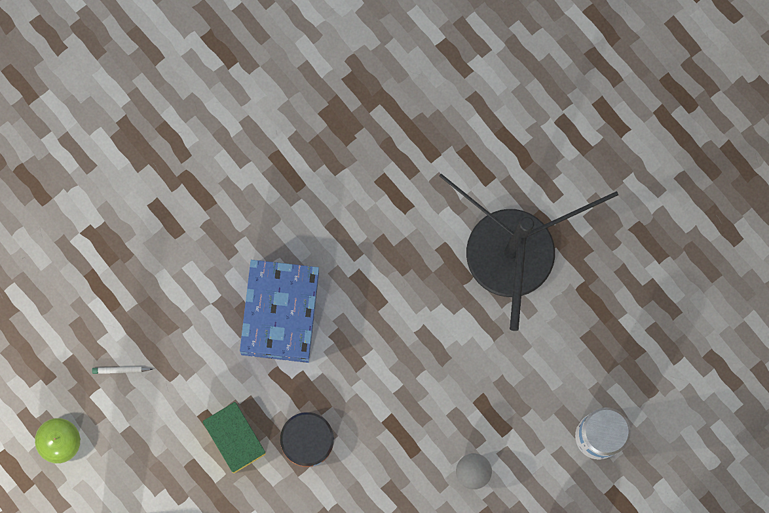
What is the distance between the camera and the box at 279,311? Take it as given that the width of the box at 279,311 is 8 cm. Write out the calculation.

True size = 8.0 cm (as stated)
Endpoints: (245, 307), (314, 315)
Size in pixels = sqrt((314 - 245)**2 + (315 - 307)**2) = 69 px
Focal length ~ 2220 px
Depth = focal length * true size / size in pixels = 2220 * 8.0 / 69 = 257.4 cm
